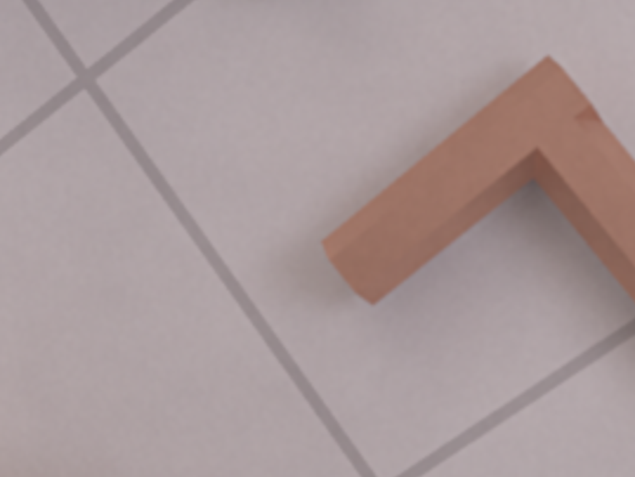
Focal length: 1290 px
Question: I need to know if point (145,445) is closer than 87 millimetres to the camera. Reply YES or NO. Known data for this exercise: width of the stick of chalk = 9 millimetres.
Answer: NO.

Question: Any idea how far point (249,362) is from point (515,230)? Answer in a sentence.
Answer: I'd say 31 millimetres.

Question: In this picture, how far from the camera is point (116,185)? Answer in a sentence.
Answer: I'd estimate 138 millimetres.

